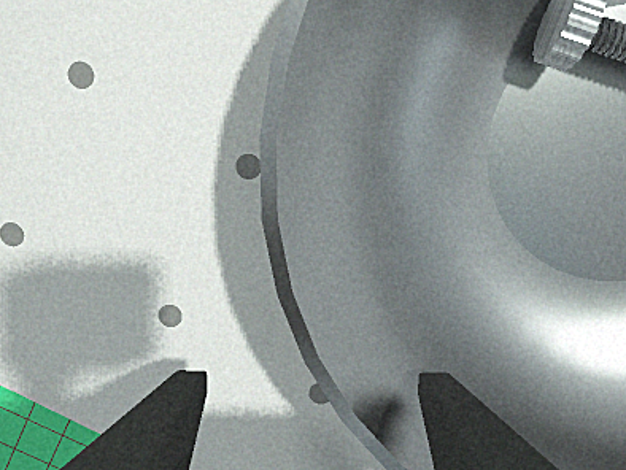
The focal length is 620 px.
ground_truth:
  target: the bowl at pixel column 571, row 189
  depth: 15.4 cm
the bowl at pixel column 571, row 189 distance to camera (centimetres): 15.4
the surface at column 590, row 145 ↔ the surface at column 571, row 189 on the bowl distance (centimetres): 1.2
